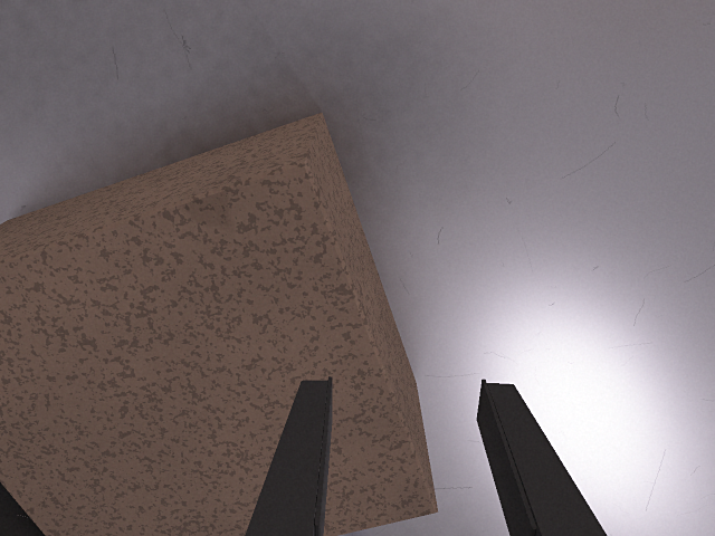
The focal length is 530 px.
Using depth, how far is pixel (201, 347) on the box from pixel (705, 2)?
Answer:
176 millimetres
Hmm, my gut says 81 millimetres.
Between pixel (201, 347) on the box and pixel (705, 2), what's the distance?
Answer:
176 millimetres
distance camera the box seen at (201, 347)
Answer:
134 millimetres
